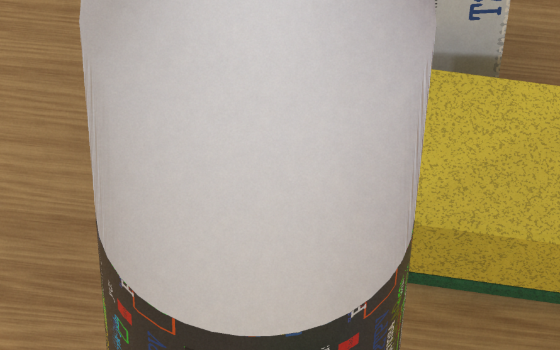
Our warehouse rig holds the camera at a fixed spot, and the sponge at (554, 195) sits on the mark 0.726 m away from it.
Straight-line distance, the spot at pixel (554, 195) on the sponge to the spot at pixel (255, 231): 0.239 m.
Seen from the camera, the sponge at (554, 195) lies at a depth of 0.726 m.
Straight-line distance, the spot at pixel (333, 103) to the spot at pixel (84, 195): 0.3 m.
